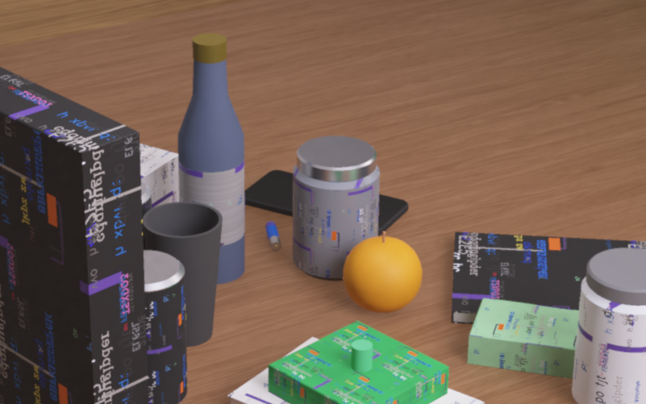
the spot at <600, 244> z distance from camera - 1.8 m
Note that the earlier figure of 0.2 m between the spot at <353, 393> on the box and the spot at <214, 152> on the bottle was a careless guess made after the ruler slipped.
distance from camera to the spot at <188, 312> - 1.6 m
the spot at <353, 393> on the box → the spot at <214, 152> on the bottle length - 0.3 m
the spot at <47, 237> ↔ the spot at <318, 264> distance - 0.4 m
